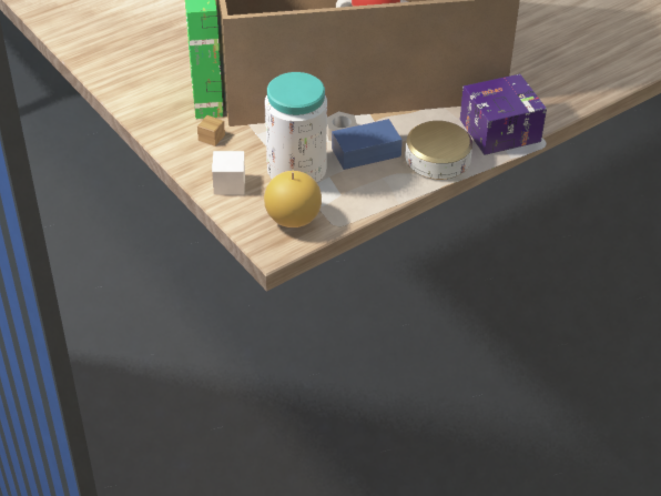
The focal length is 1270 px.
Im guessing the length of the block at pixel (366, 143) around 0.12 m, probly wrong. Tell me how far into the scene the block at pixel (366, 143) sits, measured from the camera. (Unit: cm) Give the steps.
Real size ≈ 8.9 cm
Edges: (332, 151), (399, 136)
Size in pixels = sqrt((399 - 332)^2 + (151 - 136)^2) = 69 px
Depth = focal length * real size / size in pixels = 1270 * 8.9 / 69 = 163.8 cm
